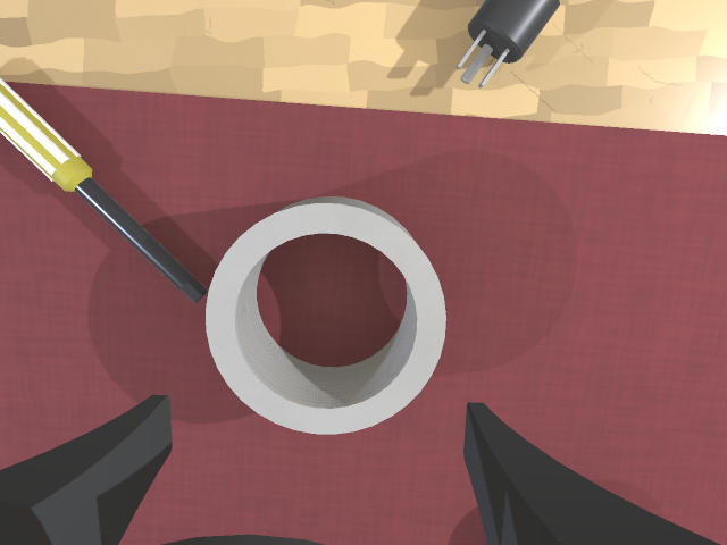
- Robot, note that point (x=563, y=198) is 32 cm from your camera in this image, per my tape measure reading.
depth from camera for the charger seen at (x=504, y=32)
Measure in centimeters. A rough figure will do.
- Around 27 cm
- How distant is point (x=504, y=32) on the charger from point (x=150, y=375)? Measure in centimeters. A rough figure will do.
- Around 29 cm
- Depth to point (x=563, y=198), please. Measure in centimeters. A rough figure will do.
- 32 cm
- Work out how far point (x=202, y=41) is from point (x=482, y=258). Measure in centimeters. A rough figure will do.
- Around 21 cm
